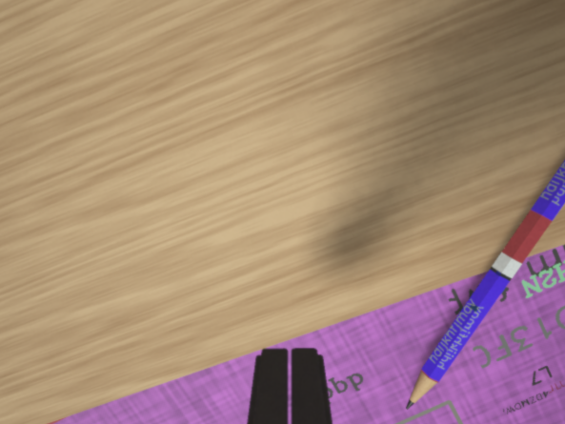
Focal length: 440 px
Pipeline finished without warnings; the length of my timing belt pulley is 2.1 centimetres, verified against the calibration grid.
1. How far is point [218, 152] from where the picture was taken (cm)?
12.8
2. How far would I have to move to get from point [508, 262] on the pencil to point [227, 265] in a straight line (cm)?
8.4
